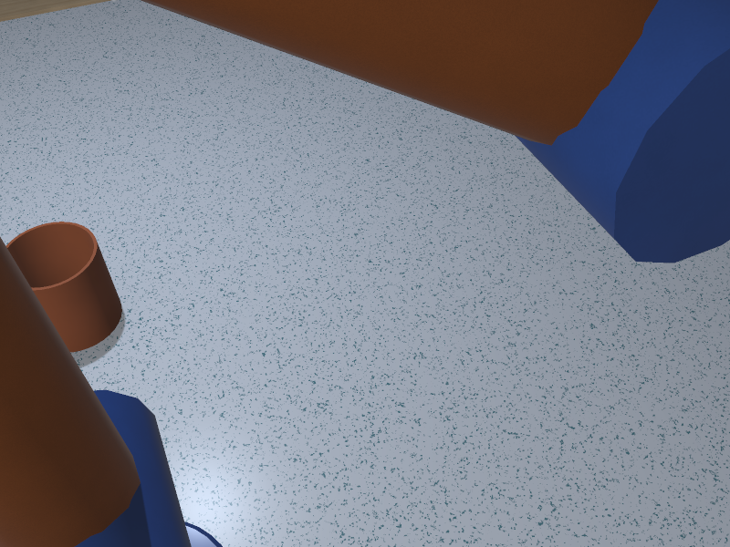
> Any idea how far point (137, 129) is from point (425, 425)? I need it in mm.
581 mm
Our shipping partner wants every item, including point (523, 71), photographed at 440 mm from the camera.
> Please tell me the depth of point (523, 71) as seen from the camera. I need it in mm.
227 mm
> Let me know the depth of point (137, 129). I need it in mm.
987 mm
